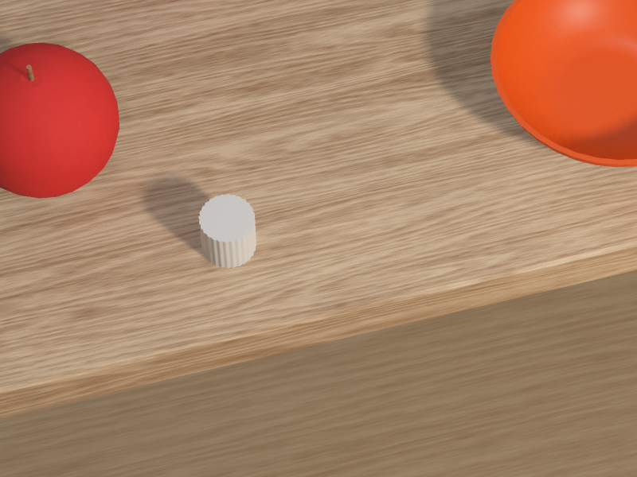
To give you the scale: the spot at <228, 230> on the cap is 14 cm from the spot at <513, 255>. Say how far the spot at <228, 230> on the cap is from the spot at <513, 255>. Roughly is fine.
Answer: 14 cm
